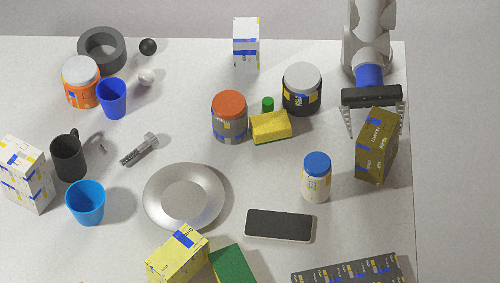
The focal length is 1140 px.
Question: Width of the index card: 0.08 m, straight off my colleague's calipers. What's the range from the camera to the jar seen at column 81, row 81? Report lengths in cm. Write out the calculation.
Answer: Physical size: about 8.4 cm
Edges: (63, 86), (100, 77)
Size in pixels = sqrt((100 - 63)^2 + (86 - 77)^2) = 38 px
Distance from the camera = focal length * physical size / size in pixels = 1140 * 8.4 / 38 = 252.0 cm
